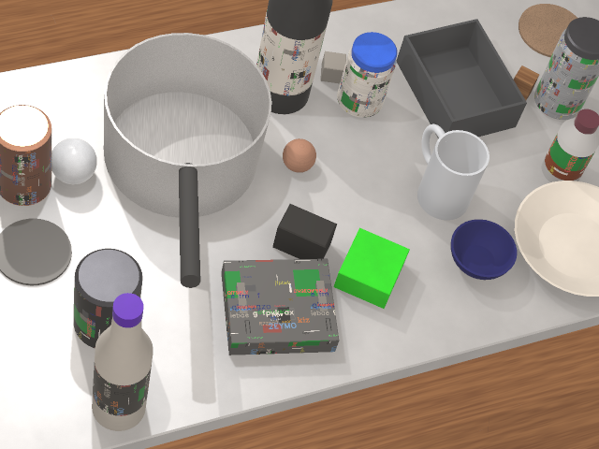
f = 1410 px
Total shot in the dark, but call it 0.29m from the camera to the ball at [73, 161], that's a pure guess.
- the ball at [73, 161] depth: 1.68m
